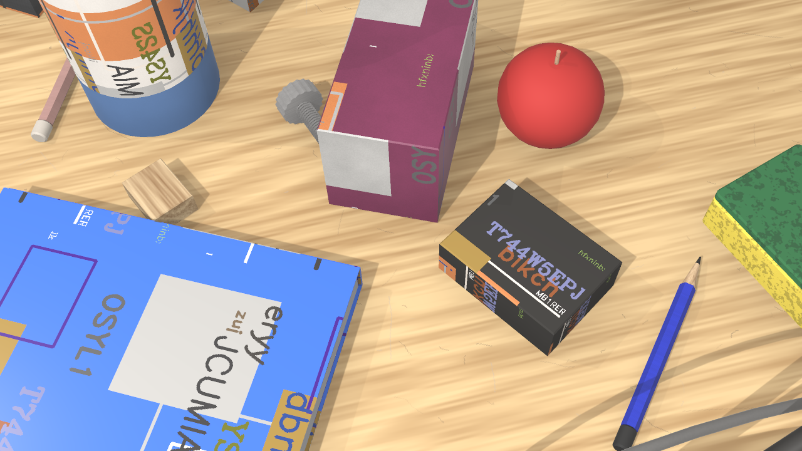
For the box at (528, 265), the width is 86 mm.
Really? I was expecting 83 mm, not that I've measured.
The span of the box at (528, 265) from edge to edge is 86 mm.
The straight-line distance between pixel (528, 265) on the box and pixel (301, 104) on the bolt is 185 mm.
